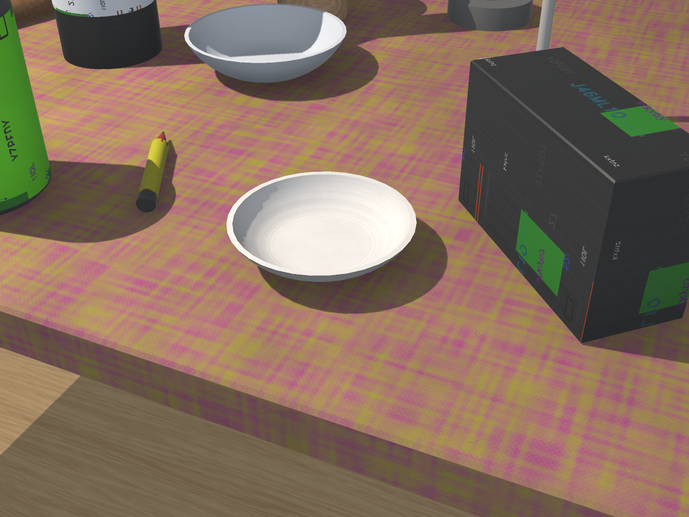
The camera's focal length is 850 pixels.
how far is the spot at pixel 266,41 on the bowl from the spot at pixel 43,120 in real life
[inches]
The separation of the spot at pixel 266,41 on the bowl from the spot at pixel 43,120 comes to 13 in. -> 13 in.
